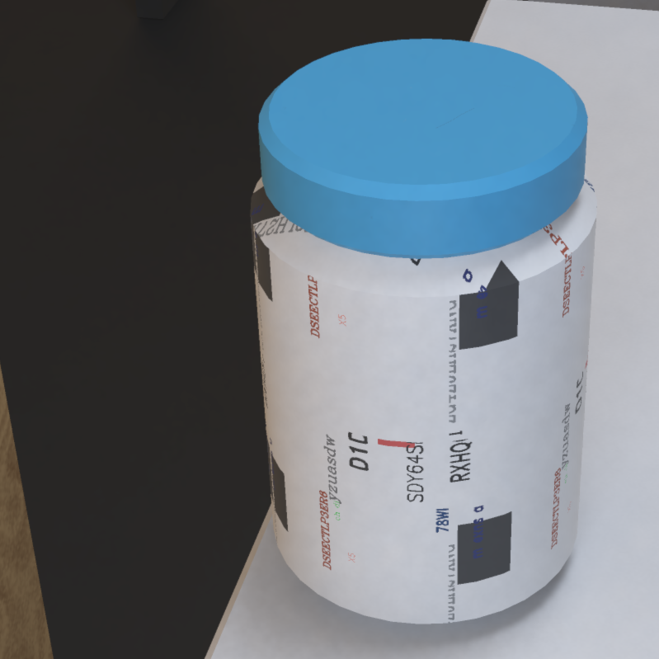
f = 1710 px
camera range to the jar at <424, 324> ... 0.301 metres
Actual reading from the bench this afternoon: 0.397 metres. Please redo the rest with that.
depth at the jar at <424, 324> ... 0.397 metres
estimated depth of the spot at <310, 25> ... 3.284 metres
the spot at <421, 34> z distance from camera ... 3.235 metres
